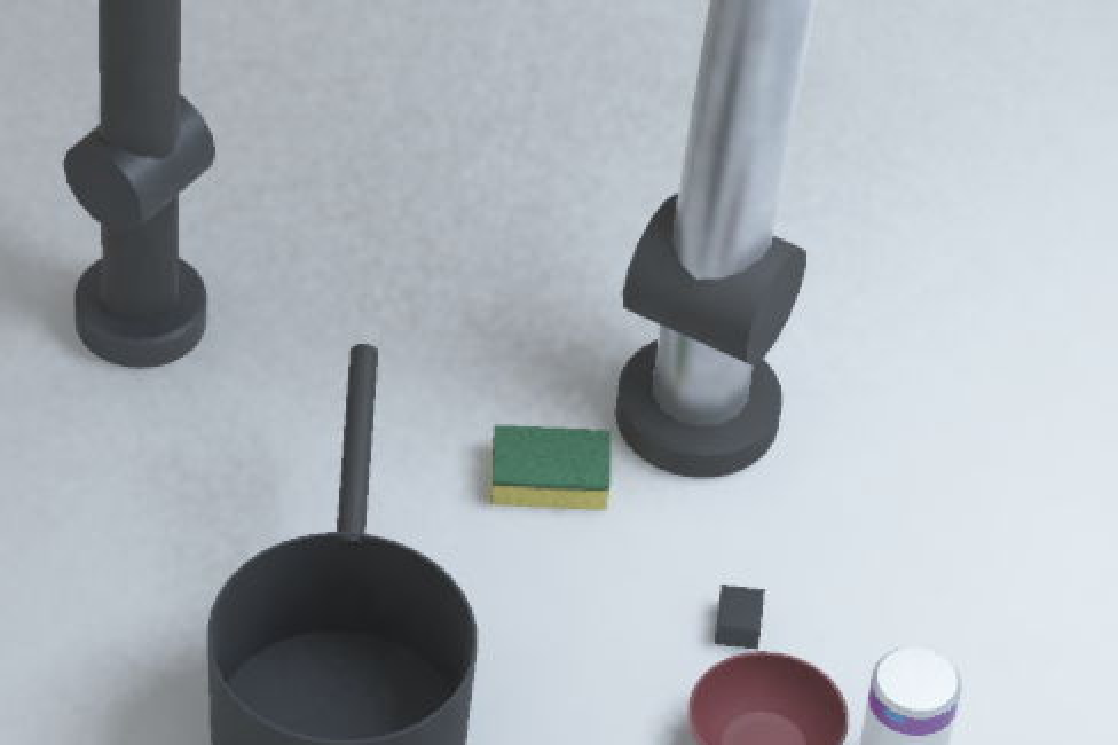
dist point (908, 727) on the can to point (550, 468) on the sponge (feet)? 1.3
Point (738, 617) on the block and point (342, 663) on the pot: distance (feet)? 1
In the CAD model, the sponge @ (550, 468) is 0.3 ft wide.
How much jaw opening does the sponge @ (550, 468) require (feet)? 0.3
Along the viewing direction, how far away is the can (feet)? 11.7
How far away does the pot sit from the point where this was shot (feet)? 12.2
